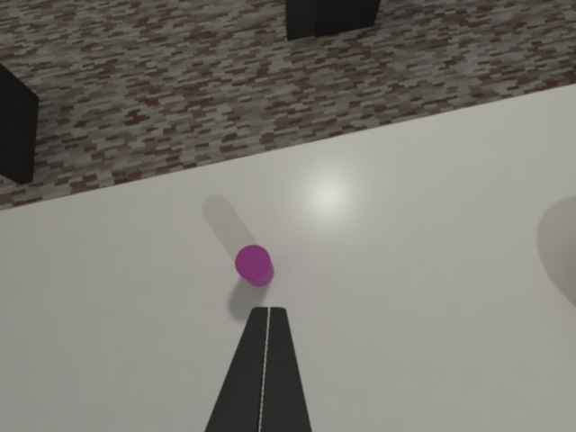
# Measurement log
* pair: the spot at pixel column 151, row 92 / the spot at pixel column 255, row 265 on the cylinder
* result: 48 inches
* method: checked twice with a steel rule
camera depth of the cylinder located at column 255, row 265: 7.1 inches.
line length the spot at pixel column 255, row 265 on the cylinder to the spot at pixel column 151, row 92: 48 inches.
